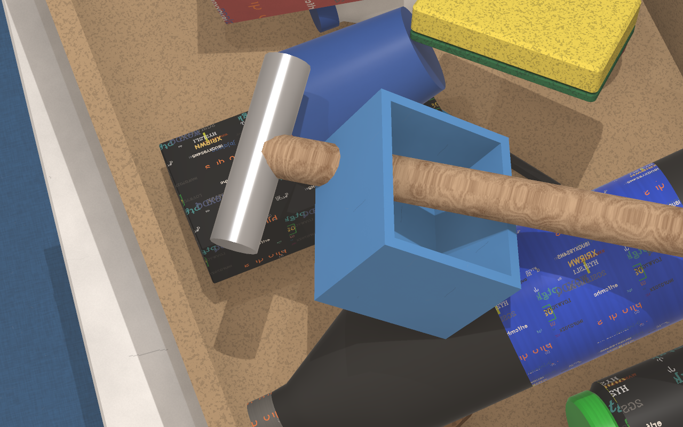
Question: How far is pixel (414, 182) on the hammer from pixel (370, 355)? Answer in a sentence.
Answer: They're about 0.104 metres apart.

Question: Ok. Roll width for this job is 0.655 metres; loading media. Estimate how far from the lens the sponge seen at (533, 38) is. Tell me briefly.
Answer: Approximately 0.762 metres.

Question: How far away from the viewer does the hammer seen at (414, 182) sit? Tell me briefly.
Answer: Roughly 0.717 metres from the viewpoint.

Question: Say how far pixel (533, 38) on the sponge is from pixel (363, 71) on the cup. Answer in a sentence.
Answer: I get 0.102 metres.

